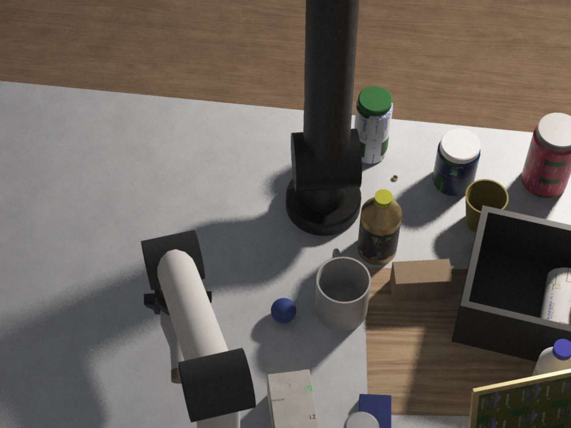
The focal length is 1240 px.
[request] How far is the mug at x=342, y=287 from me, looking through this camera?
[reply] 2.11 meters
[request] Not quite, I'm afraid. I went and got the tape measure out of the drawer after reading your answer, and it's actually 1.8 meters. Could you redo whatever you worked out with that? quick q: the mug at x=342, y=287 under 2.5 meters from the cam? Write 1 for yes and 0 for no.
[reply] 1
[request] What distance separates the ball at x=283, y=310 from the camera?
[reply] 1.74 meters
